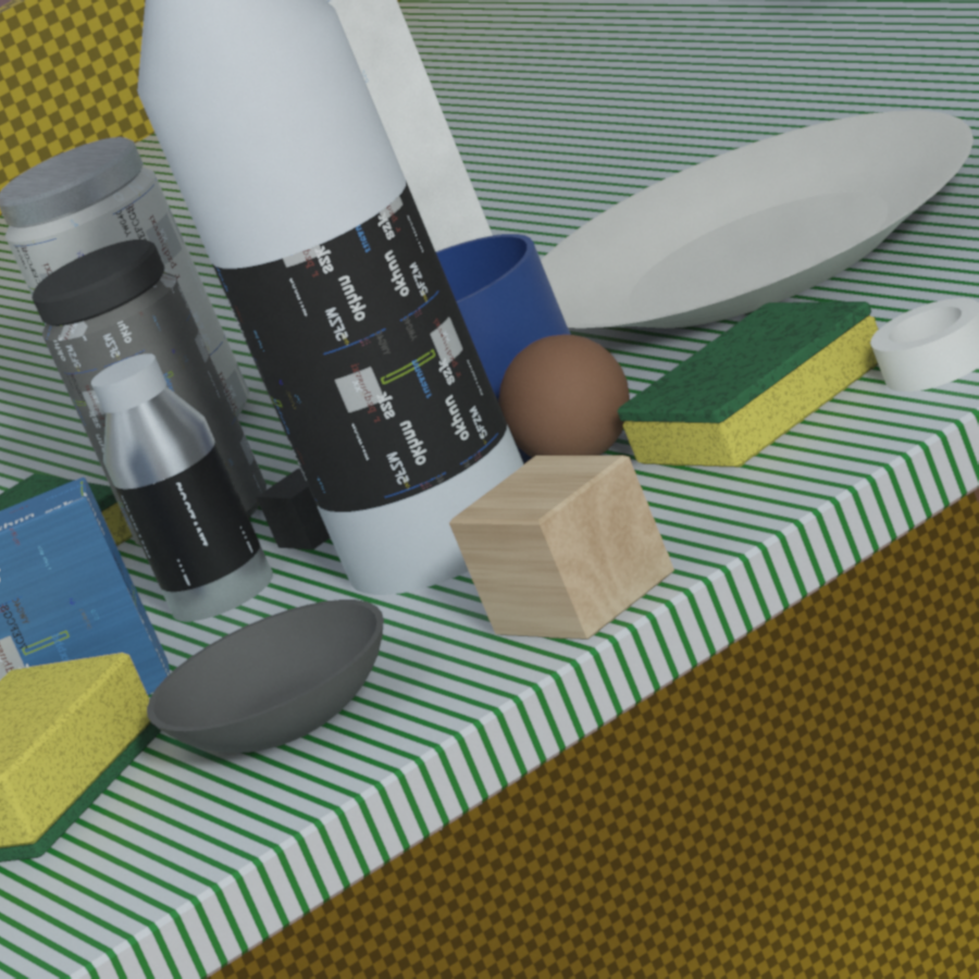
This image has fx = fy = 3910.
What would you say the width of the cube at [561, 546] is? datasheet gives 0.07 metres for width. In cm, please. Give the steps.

True span: about 7.0 cm (from the question)
Answer: 7.0 cm
